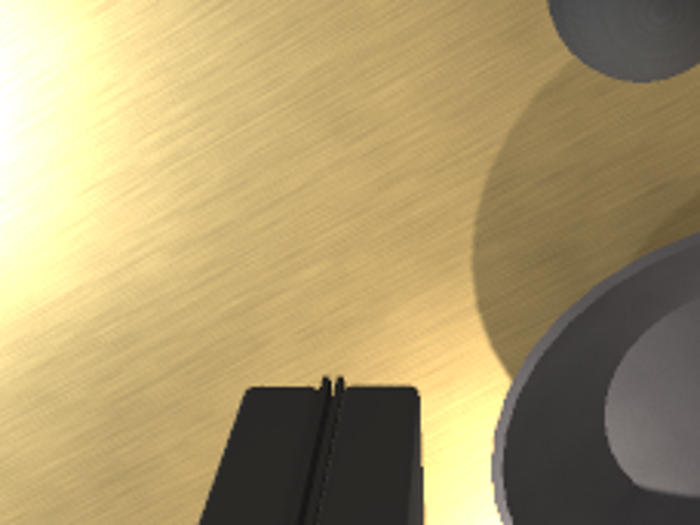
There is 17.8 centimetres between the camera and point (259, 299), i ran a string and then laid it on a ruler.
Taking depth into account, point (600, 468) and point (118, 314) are 10.4 centimetres apart.
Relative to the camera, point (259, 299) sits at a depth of 17.8 centimetres.
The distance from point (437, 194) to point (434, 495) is 7.5 centimetres.
